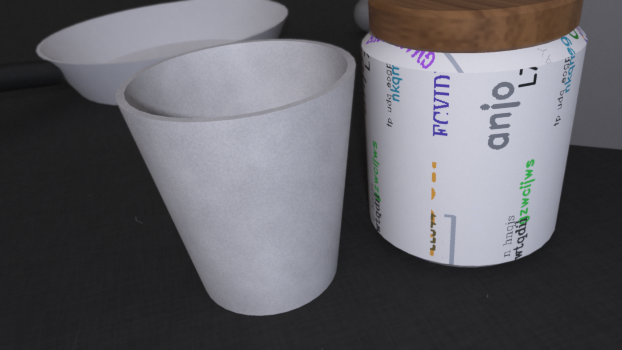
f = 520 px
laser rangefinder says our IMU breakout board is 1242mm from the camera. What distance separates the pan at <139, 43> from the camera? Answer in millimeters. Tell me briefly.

The camera is separated from the pan at <139, 43> by 595mm.

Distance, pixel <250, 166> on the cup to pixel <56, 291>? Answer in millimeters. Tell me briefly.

A straight line from pixel <250, 166> on the cup to pixel <56, 291> would be 137mm long.

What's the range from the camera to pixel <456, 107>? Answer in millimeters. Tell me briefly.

The z-distance from the camera to pixel <456, 107> is 187mm.

